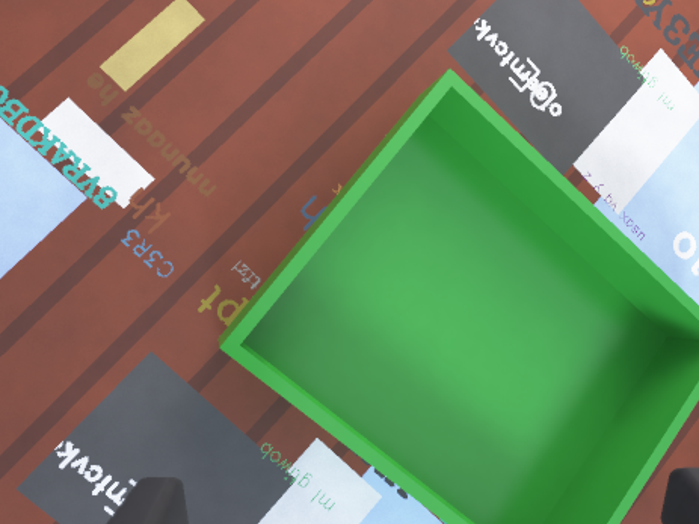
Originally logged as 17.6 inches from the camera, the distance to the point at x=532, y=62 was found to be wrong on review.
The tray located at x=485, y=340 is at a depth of 14.5 inches.
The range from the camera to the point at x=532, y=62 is 15.1 inches.
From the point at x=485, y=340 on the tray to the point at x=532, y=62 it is 7 inches.
